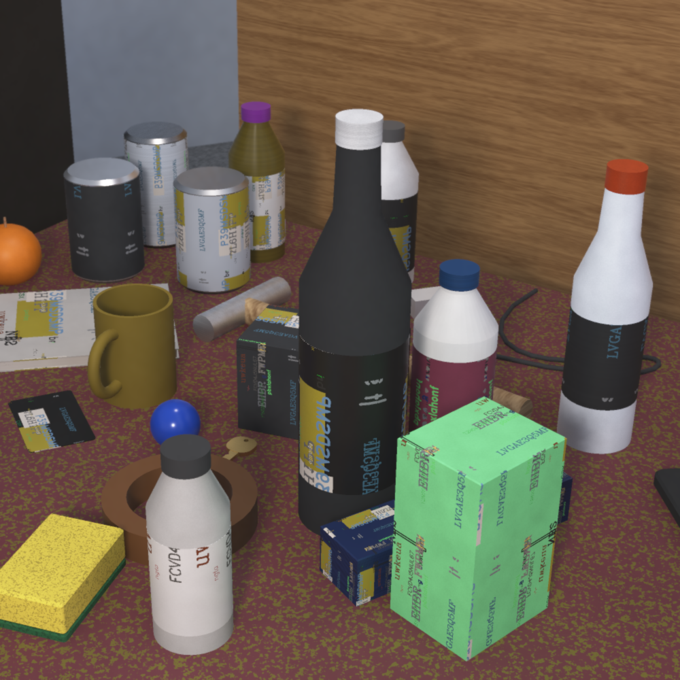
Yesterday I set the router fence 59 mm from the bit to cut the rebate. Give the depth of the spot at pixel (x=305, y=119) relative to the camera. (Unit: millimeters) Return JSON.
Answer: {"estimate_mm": 1634}
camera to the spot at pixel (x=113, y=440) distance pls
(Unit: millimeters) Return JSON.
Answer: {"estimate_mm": 1026}
